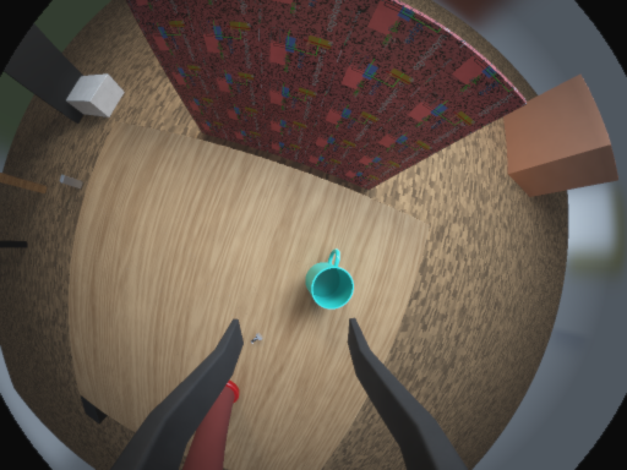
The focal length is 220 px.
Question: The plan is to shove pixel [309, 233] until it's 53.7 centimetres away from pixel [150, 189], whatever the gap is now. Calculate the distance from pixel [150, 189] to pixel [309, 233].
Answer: The segment joining pixel [150, 189] and pixel [309, 233] has a length of 45.2 centimetres.

